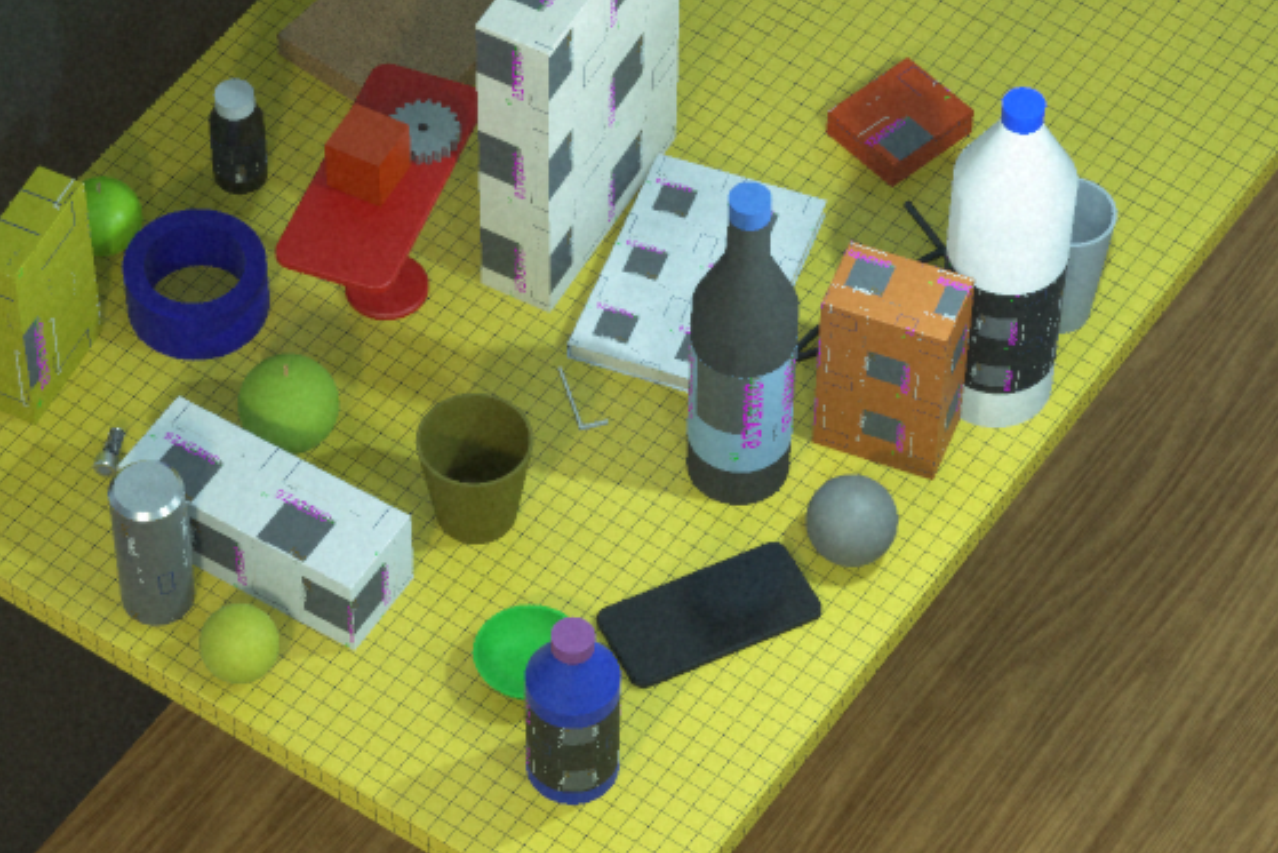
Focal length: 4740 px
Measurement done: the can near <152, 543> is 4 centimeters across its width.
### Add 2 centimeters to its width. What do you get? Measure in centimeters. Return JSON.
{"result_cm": 6}

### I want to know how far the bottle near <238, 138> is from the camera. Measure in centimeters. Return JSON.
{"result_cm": 282}

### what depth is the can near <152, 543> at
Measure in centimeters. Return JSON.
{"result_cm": 259}

